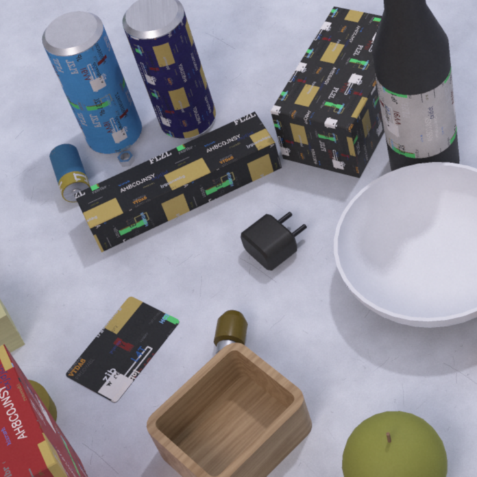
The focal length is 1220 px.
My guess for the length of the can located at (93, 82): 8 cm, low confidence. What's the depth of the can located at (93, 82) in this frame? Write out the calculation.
Physical size ≈ 13.8 cm
Endpoints: (64, 13), (120, 152)
Size in the image = sqrt((120 - 64)^2 + (152 - 13)^2) = 150 px
Depth = focal length * physical size / size in the image = 1220 * 13.8 / 150 = 112.2 cm
